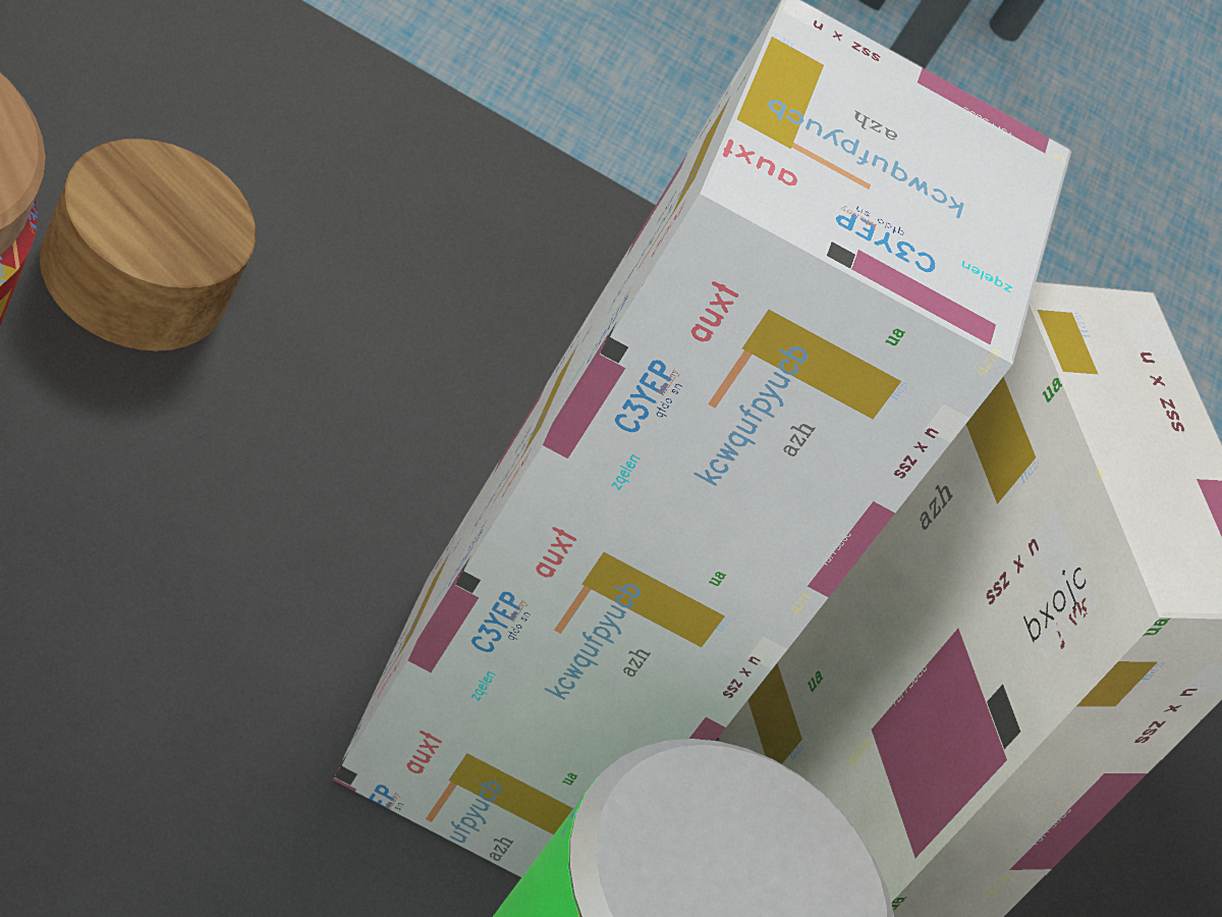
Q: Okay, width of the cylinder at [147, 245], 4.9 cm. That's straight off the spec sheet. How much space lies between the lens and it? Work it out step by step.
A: Real size ≈ 4.9 cm (given)
Endpoints: (55, 208), (237, 281)
Apparent size = √((237 - 55)² + (281 - 208)²) = 196 px
Focal length ≈ 2870 px
Distance from the camera = focal length · real size / apparent size = 2870 · 4.9 / 196 = 71.8 cm
